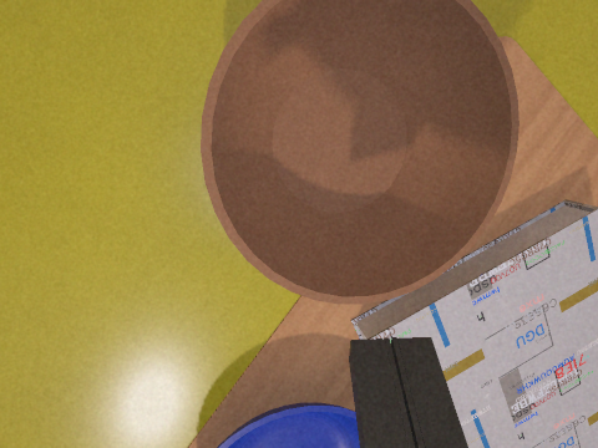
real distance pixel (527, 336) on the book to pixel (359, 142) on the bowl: 12.5 centimeters.
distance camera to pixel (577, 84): 17.7 centimeters.
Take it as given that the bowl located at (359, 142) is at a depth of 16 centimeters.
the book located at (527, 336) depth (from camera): 18.8 centimeters.
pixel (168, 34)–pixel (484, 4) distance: 12.8 centimeters.
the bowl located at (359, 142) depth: 16 centimeters.
